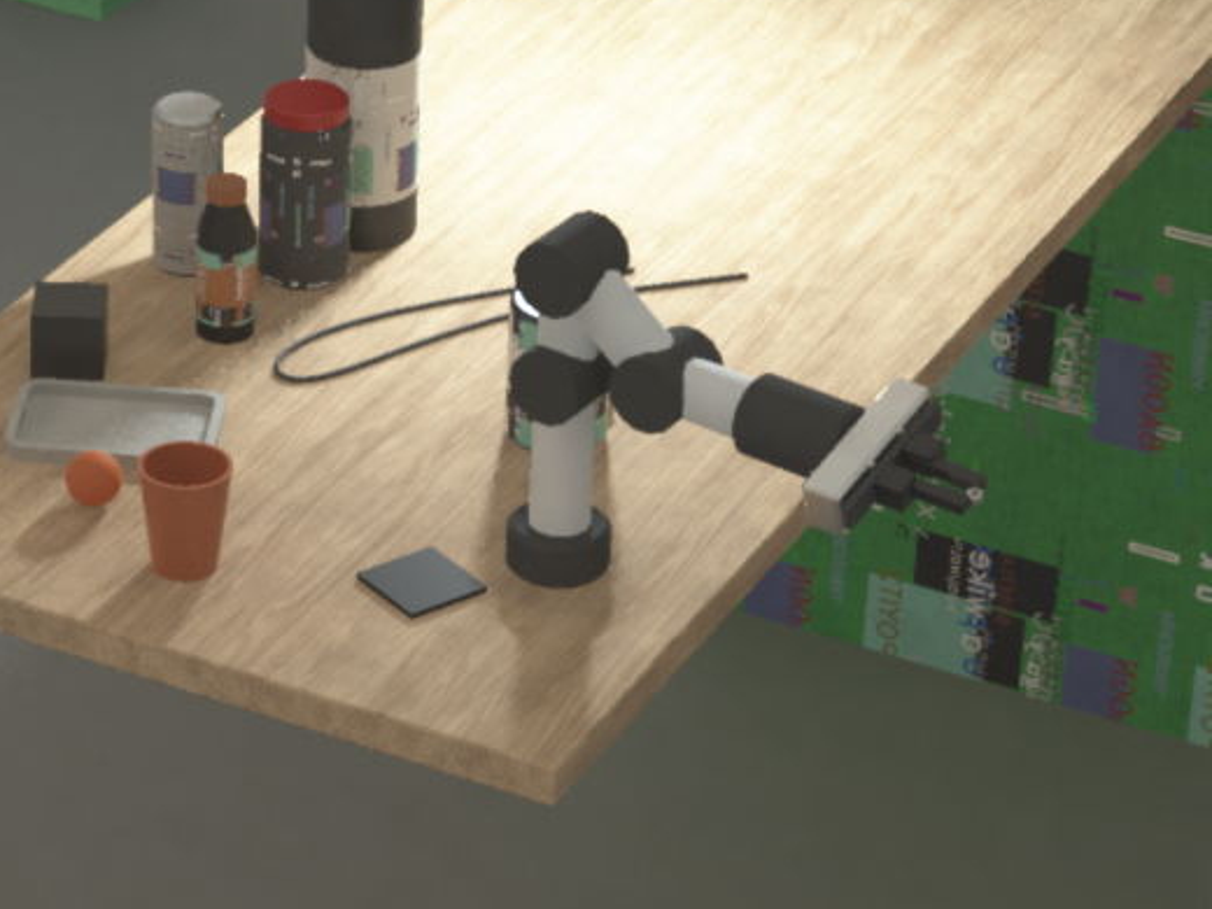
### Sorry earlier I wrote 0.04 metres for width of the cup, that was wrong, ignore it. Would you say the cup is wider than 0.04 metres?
yes

